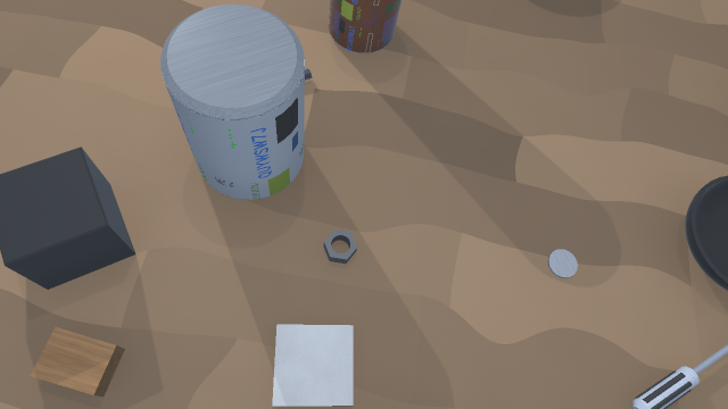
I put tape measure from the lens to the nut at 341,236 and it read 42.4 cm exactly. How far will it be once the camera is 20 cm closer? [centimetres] Going by the figure you gave, it's 22.4 cm.
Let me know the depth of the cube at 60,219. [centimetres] 34.8 cm from the camera.
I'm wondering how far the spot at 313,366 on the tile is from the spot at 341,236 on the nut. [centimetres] Straight line: 10.1 cm.
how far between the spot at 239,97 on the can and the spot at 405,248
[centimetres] Straight line: 18.7 cm.
